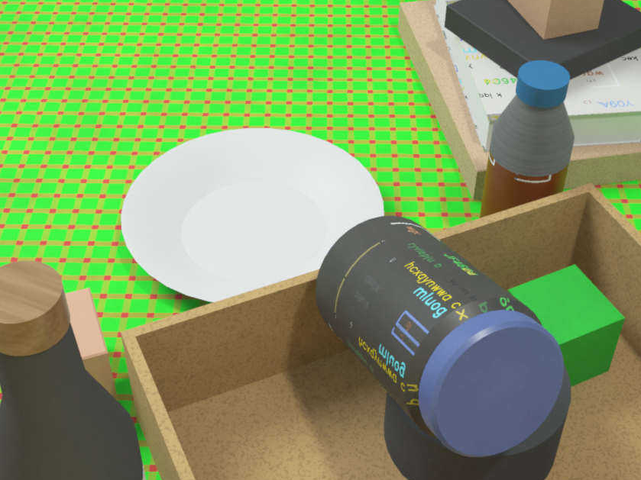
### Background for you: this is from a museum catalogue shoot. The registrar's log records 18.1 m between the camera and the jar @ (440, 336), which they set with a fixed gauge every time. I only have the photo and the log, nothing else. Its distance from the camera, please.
It looks closer to 18.1 in, so I'd double-check that 18.1 m.

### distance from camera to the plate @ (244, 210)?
About 28.7 in from the camera.

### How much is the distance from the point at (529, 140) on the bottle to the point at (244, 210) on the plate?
Looks like 8.4 in.

